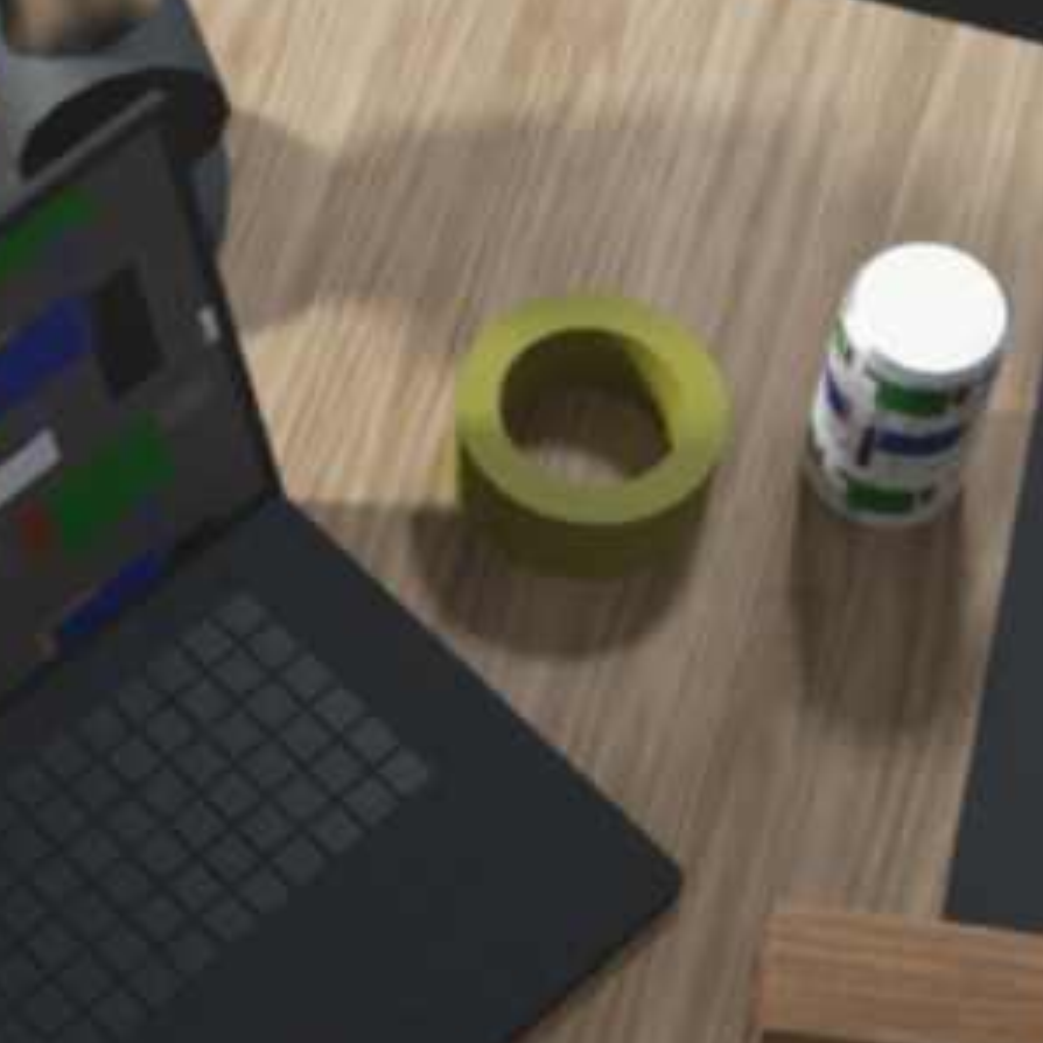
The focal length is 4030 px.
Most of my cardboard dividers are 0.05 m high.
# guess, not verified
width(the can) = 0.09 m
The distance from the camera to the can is 1.57 m.
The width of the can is 0.06 m.
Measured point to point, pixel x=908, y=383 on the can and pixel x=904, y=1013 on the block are 0.24 m apart.
